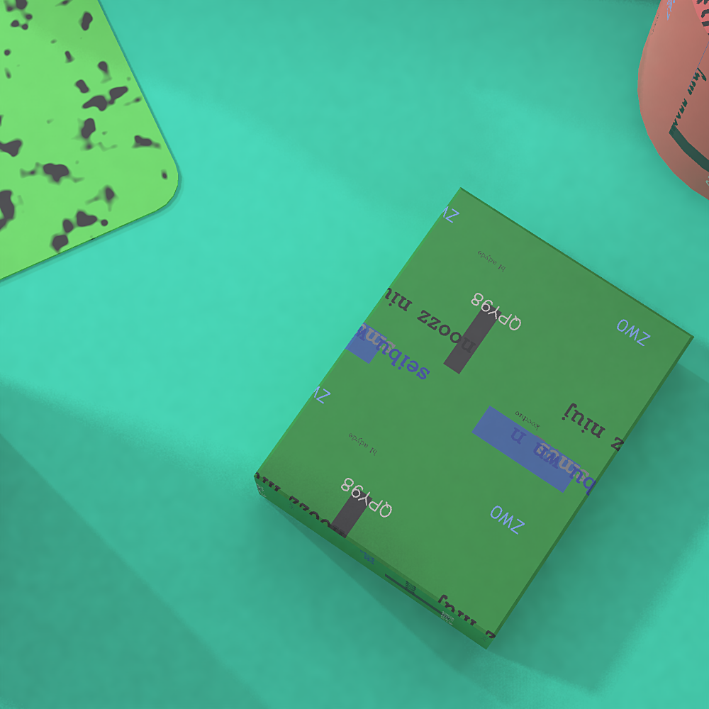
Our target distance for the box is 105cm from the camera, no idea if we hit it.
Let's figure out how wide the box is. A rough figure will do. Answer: around 7cm
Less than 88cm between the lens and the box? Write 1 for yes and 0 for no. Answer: 1
